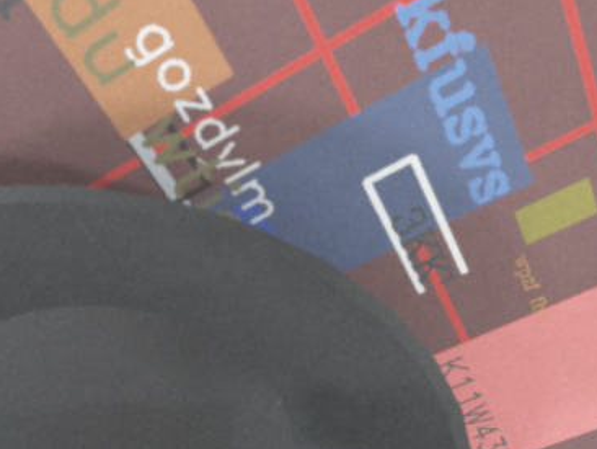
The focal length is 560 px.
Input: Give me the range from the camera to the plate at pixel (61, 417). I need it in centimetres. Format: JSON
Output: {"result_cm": 13.4}
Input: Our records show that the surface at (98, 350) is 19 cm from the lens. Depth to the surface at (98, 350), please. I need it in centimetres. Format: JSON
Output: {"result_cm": 19}
